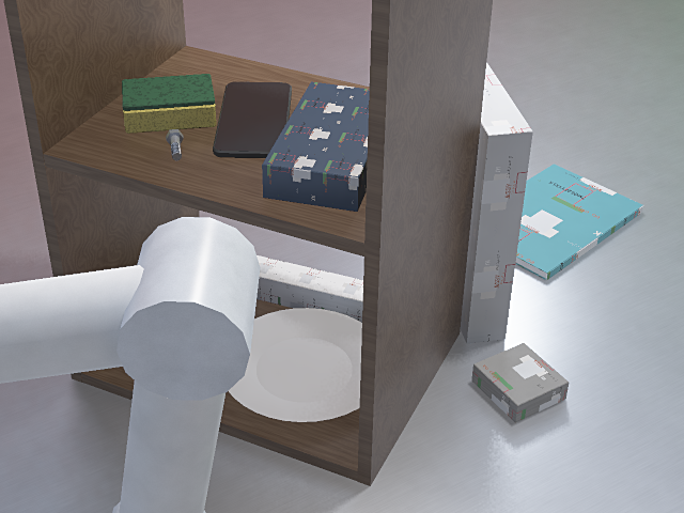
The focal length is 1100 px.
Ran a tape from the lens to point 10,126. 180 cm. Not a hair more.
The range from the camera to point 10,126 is 180 cm.
